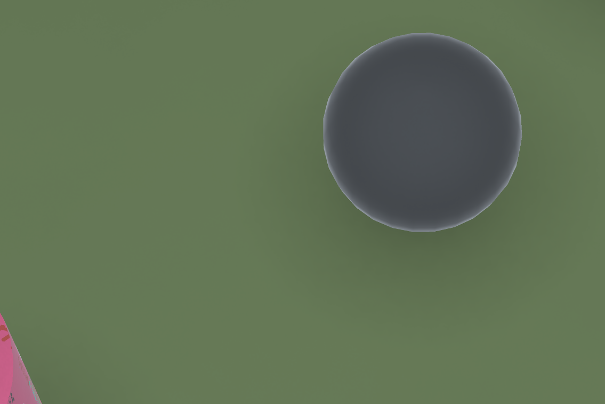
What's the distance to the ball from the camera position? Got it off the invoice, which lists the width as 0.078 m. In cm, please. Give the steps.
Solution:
Real size ~ 7.8 cm (given)
Opposite edges: (323, 132), (521, 132)
Size in the image = 521 - 323 = 198 px
Focal length ~ 2010 px
Depth = focal length * real size / size in the image = 2010 * 7.8 / 198 = 79.2 cm
